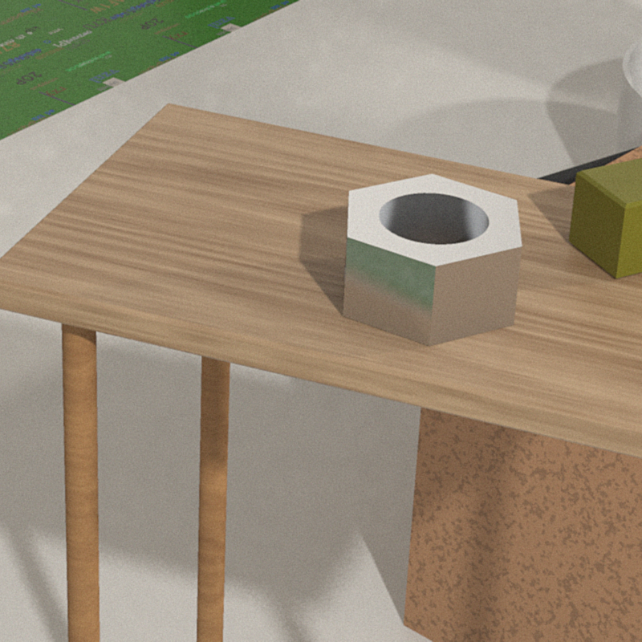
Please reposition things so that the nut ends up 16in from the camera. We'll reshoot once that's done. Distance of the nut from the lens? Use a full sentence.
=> The range from the camera to the nut is 18in.
